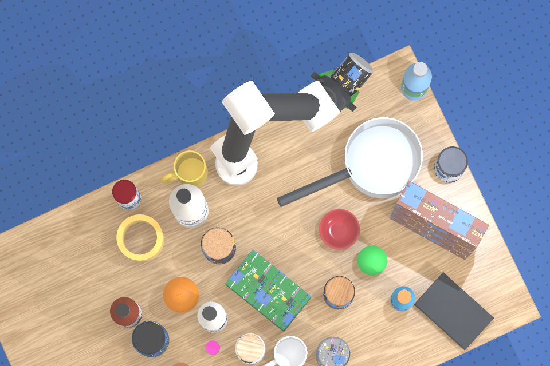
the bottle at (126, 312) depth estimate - 4.3 meters.
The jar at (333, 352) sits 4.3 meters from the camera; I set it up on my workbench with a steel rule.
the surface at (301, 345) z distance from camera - 4.5 meters.
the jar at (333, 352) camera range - 4.3 meters.
